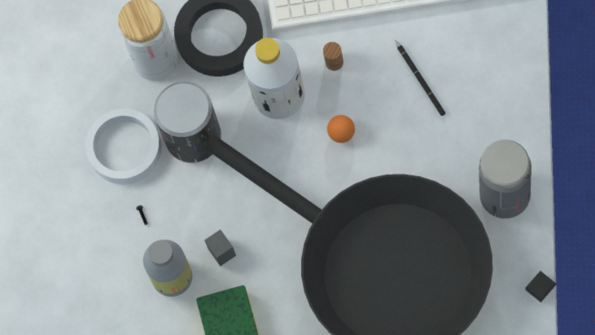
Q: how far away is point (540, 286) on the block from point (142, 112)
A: 0.57 m
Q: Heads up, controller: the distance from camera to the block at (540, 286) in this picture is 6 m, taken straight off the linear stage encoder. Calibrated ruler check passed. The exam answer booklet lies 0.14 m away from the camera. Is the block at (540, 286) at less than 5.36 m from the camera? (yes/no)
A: No
